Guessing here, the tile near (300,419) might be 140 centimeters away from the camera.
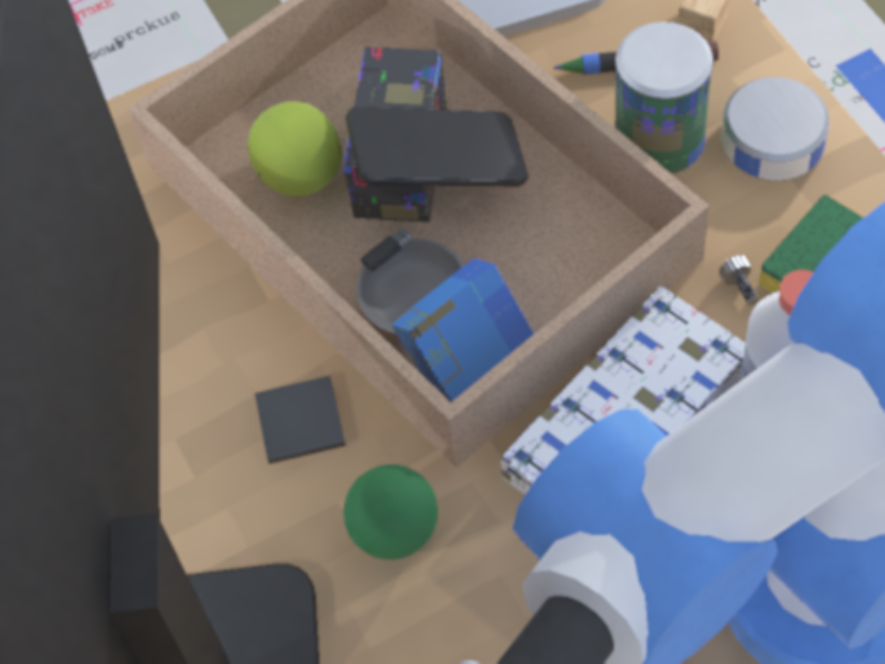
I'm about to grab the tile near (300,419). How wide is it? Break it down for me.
Distance ≈ 130.2 cm
Opposite edges: (262, 428), (337, 410)
Size in the image = √((337 - 262)² + (428 - 410)²) = 77 px
Focal length ≈ 1760 px
Physical size = distance · size in the image / focal length = 130.2 · 77 / 1760 = 5.7 cm
